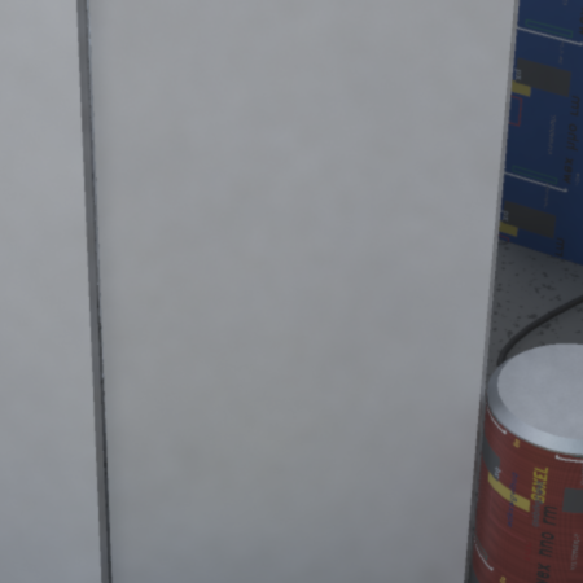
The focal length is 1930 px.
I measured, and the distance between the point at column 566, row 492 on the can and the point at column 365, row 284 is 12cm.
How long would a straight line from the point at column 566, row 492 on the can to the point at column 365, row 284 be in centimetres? 12 cm
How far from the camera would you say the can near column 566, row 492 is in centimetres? 78.5 cm
